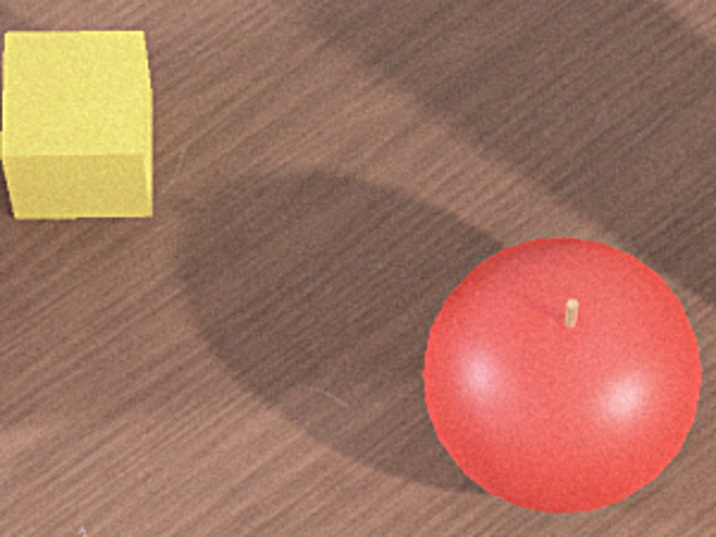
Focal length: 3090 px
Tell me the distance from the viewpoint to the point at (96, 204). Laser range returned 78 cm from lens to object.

78 cm.

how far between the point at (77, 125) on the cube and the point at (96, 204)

2.8 cm.

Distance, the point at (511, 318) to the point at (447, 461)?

6.2 cm.

